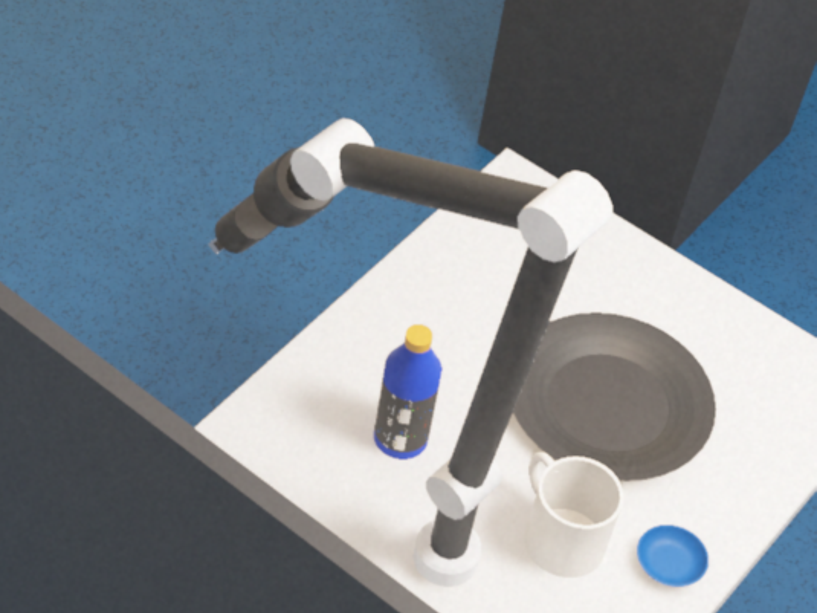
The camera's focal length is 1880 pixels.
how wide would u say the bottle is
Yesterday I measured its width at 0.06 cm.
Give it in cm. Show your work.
0.06 cm can't be right, so I'll go by the picture.
Distance ≈ 206.7 cm
Edge pixels: (380, 387), (437, 396)
Span in the image = √((437 - 380)² + (396 - 387)²) = 58 px
Real span = distance · span in the image / focal length = 206.7 · 58 / 1880 = 6.4 cm
